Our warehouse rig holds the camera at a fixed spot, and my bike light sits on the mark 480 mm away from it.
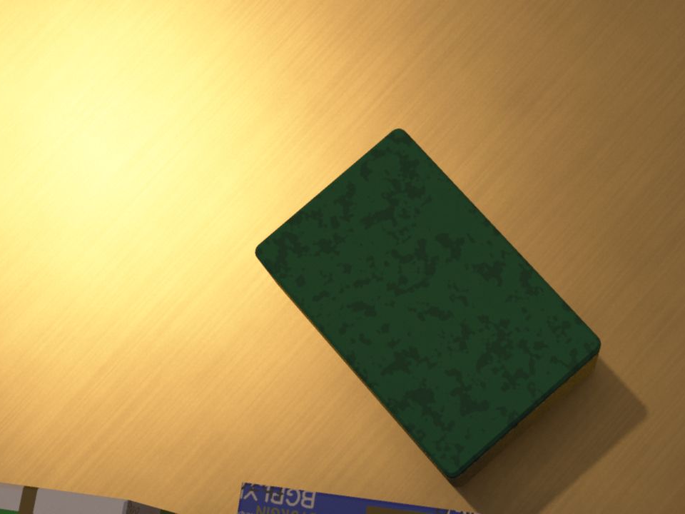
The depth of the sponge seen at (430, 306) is 390 mm.
